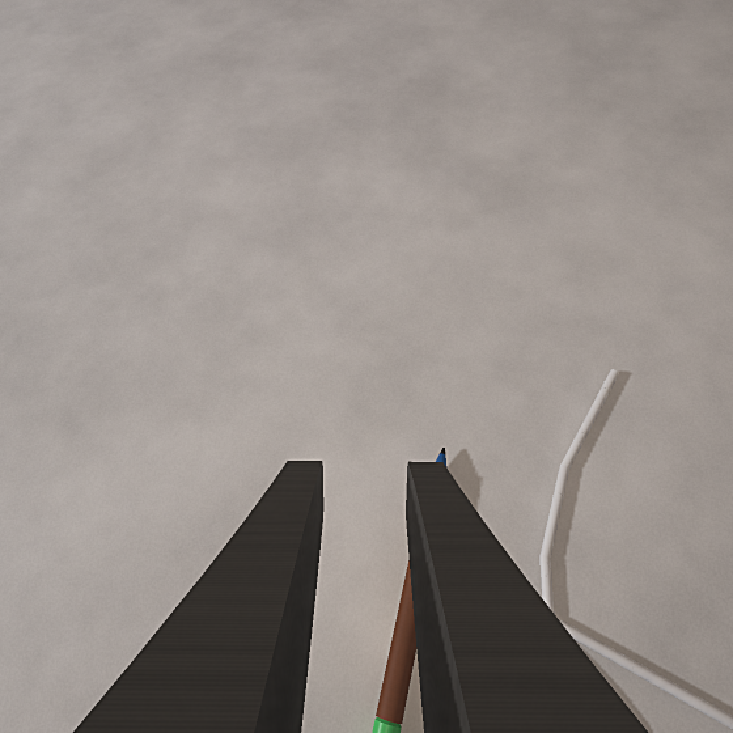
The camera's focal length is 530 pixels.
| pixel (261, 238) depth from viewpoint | 295 mm |
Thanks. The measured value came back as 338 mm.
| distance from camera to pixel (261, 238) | 338 mm |
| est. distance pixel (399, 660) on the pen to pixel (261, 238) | 250 mm |
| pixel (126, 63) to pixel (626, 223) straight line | 415 mm |
